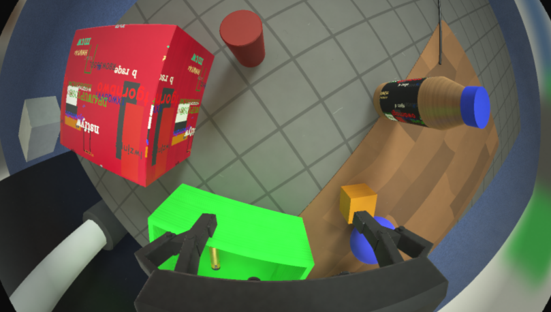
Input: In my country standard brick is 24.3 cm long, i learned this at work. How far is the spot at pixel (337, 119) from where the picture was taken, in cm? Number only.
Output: 20.7
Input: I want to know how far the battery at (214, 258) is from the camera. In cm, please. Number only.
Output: 23.4
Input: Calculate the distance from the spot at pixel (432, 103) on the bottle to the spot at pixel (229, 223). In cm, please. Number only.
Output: 21.4
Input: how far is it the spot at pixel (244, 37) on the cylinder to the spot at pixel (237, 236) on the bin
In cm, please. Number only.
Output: 16.8
